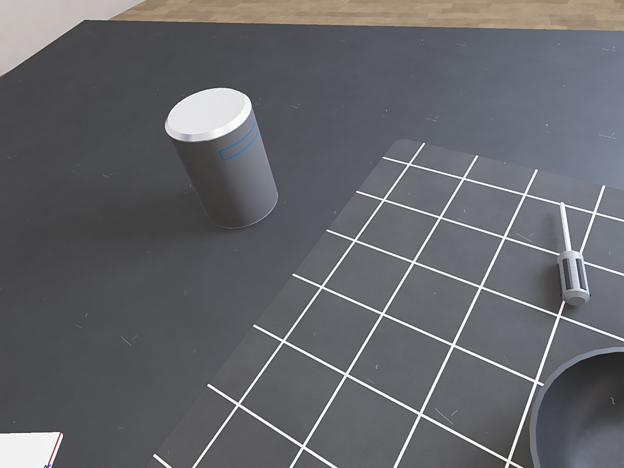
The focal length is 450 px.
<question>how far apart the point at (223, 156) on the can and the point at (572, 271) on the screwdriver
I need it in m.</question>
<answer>0.277</answer>
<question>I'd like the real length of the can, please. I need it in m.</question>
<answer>0.125</answer>
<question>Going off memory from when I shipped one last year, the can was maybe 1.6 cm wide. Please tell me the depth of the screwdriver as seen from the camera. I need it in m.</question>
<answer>0.324</answer>
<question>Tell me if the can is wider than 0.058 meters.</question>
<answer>Yep</answer>
